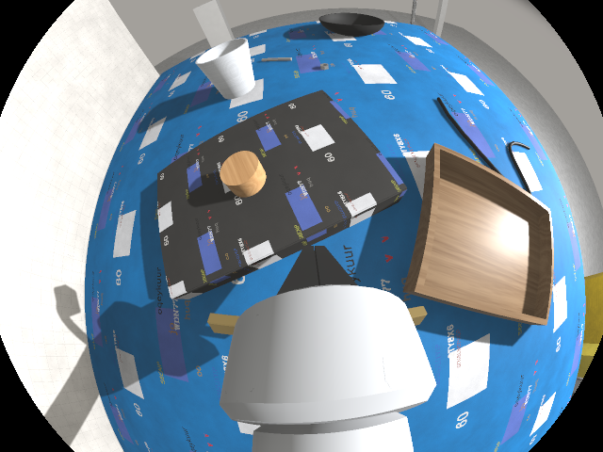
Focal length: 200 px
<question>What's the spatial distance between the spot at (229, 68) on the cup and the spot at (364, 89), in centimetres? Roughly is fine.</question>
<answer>19 cm</answer>
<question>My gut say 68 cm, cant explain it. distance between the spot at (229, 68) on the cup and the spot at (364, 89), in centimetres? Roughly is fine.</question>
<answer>19 cm</answer>
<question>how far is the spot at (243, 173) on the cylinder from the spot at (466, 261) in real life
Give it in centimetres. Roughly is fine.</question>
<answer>21 cm</answer>
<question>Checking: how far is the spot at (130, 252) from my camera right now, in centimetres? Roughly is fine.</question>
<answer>20 cm</answer>
